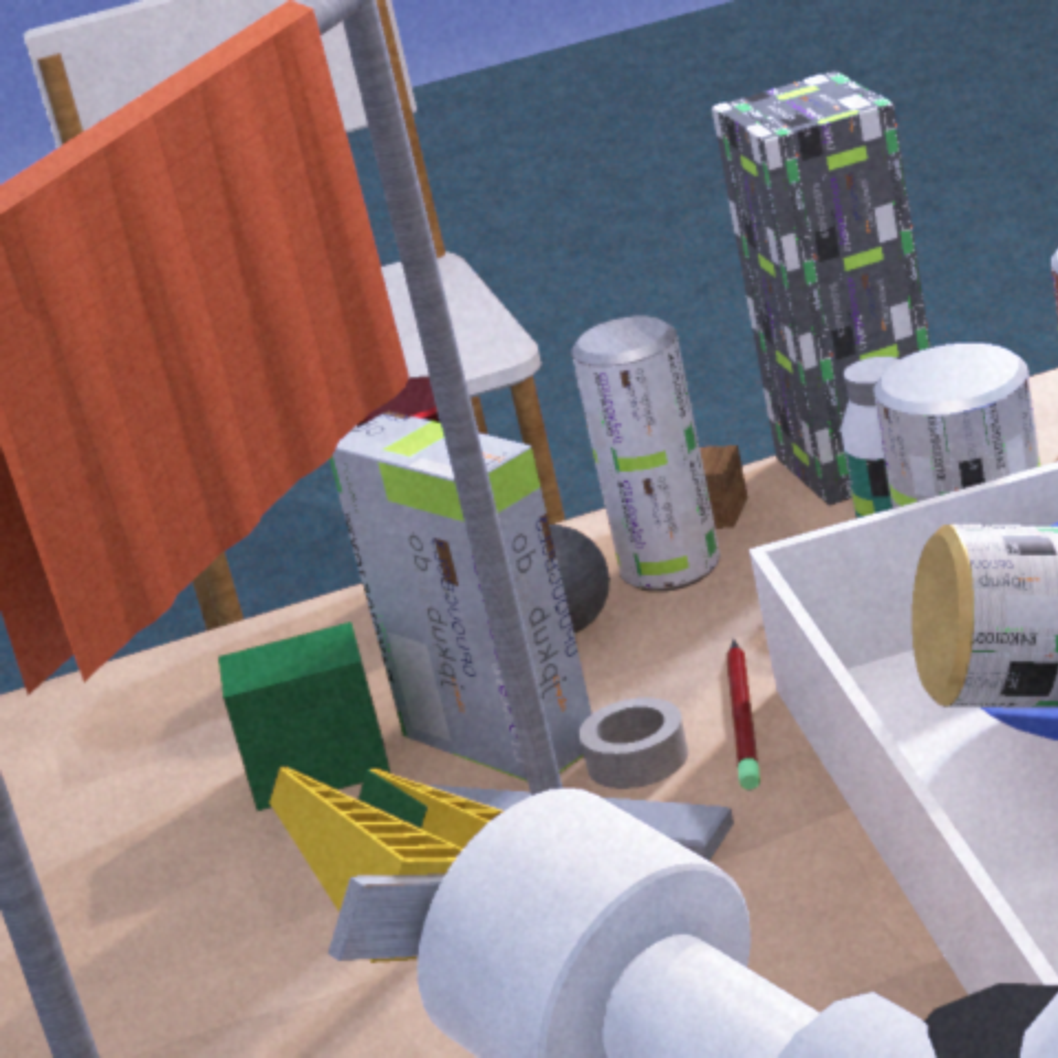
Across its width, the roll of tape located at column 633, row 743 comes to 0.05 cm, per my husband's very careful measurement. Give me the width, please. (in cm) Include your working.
0.05 cm can't be right, so I'll go by the picture.
Distance from the camera ≈ 122.0 cm
Endpoints: (585, 752), (684, 733)
Size in pixels = √((684 - 585)² + (752 - 733)²) = 101 px
Focal length ≈ 2710 px
Actual size = distance from the camera · size in pixels / focal length = 122.0 · 101 / 2710 = 4.5 cm
